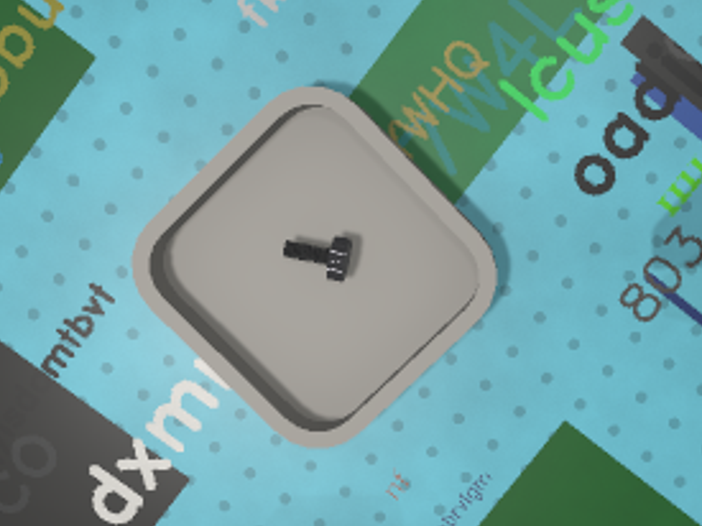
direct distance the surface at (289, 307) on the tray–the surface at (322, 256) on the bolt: 3 cm.
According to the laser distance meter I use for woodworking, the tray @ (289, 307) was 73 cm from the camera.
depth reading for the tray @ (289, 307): 73 cm.
